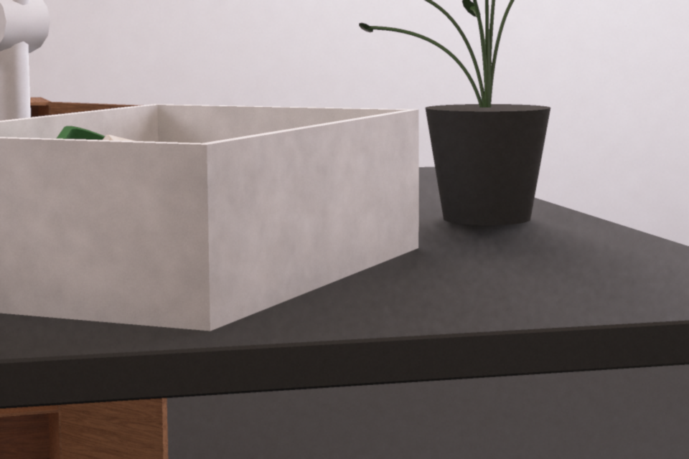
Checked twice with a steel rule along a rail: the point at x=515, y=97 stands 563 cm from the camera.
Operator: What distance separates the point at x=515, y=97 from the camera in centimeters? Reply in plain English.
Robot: The point at x=515, y=97 sits 563 cm from the camera.
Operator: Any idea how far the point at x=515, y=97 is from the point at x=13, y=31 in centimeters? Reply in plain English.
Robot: The direct distance between the point at x=515, y=97 and the point at x=13, y=31 works out to 377 cm.
